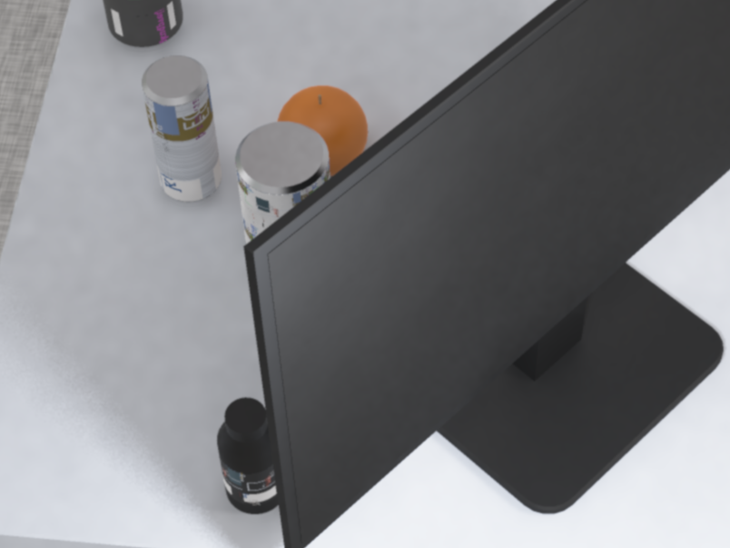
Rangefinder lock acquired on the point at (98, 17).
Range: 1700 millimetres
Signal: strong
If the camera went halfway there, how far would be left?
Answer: 850 millimetres.
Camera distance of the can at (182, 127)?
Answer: 1485 millimetres.
